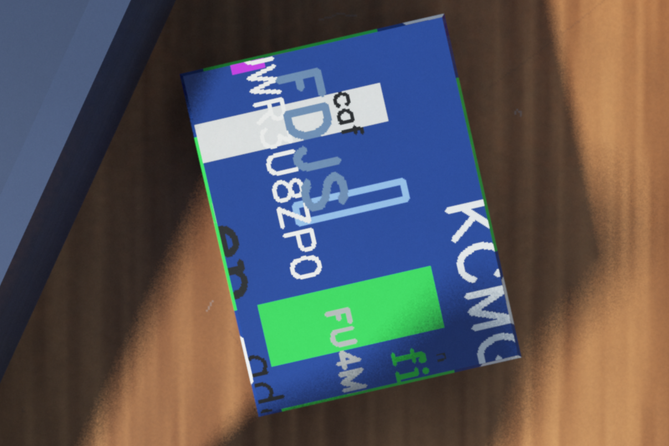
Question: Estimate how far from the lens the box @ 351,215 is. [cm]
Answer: 43.9 cm or so.

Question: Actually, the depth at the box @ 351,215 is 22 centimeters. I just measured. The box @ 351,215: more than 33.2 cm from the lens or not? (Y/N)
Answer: N

